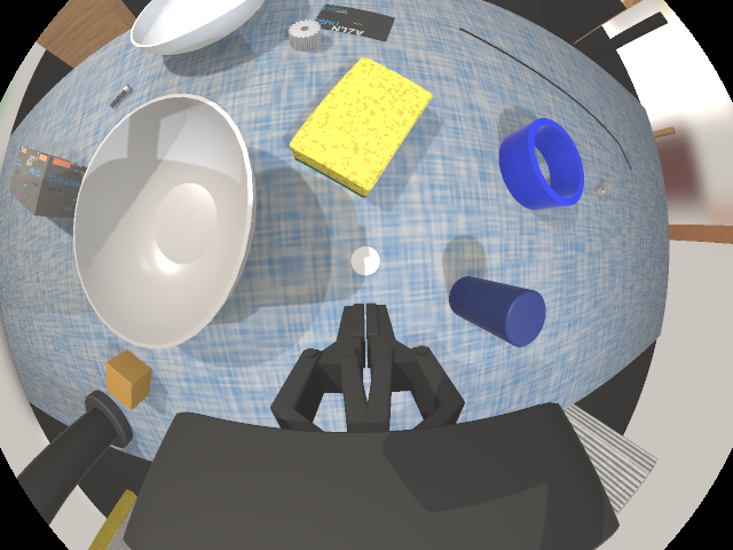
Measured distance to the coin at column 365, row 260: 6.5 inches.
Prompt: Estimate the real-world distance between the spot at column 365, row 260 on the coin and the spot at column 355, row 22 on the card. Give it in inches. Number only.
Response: 8.5

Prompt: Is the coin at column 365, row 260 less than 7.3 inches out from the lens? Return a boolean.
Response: true

